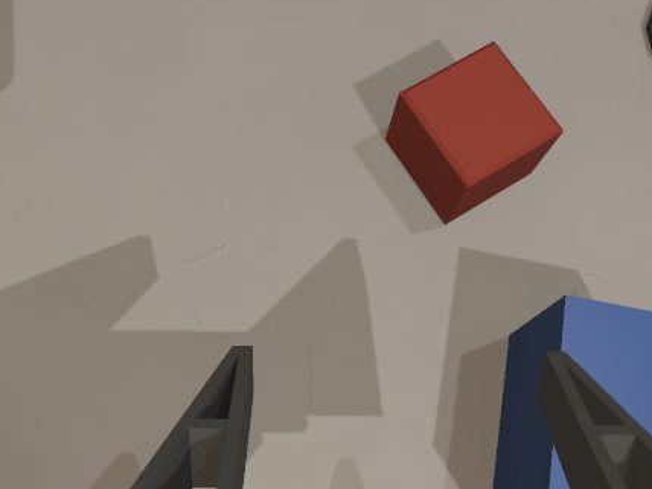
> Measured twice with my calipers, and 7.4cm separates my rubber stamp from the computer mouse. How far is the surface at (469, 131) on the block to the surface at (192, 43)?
11.1cm
